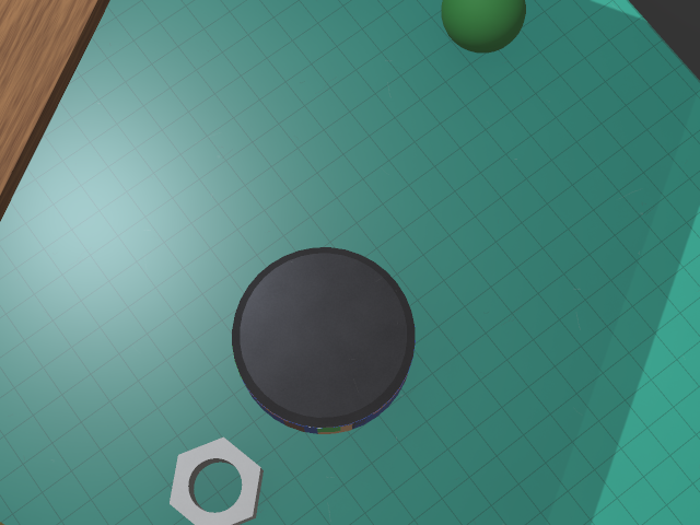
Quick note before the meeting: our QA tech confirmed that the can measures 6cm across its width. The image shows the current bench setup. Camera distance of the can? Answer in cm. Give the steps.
Real size ≈ 6.0 cm (as stated)
Edge pixels: (232, 340), (415, 340)
Size in pixels = 415 - 232 = 183 px
Focal length ≈ 1180 px
Distance = focal length × real size / size in pixels = 1180 × 6.0 / 183 = 38.7 cm
